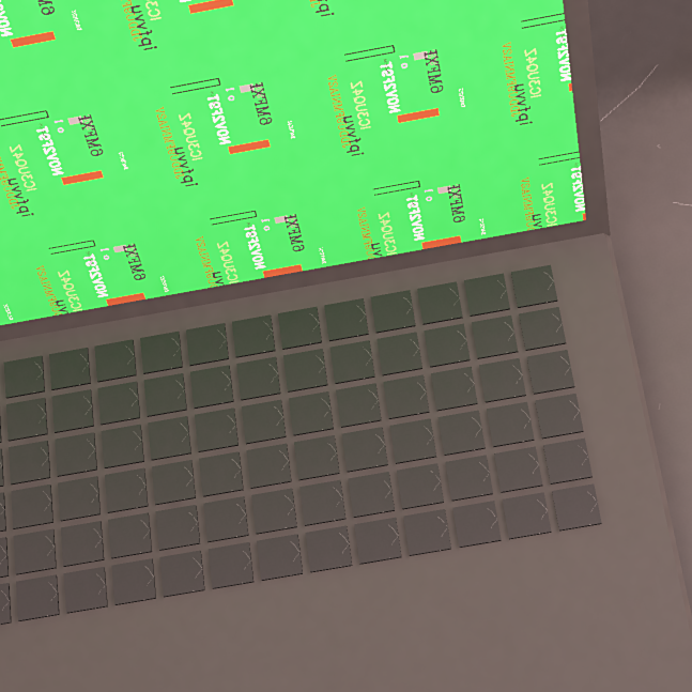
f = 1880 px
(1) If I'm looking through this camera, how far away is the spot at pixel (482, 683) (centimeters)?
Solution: 68.4 centimeters
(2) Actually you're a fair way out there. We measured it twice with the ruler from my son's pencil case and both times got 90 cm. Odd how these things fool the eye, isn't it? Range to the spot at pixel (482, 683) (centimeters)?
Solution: 90 centimeters
